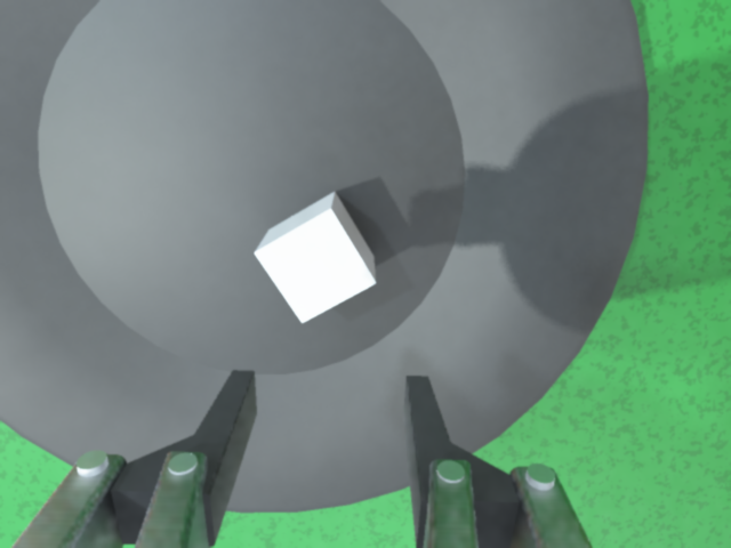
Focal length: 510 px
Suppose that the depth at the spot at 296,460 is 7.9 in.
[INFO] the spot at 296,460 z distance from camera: 7.9 in
